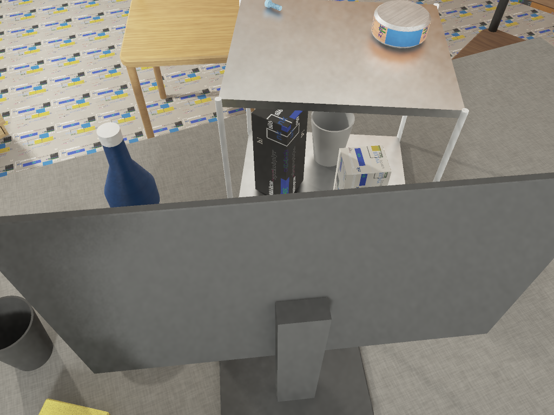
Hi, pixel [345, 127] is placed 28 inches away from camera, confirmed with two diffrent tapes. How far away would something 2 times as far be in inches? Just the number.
56
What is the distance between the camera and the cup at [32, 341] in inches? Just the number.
19.7
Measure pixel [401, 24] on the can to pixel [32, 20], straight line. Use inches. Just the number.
72.2
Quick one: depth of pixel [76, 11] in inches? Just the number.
75.1
